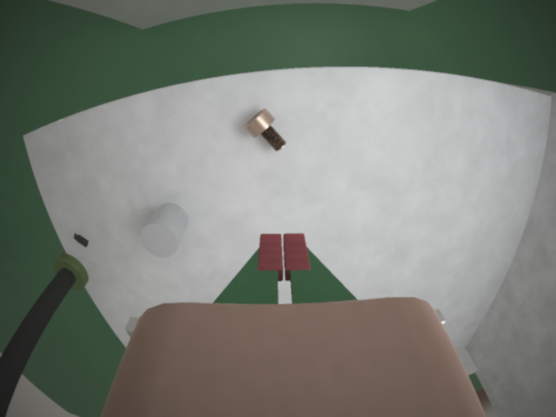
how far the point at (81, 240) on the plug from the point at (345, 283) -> That's roughly 51.8 centimetres.
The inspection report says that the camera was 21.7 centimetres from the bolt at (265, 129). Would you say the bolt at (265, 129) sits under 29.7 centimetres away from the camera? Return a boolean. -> True
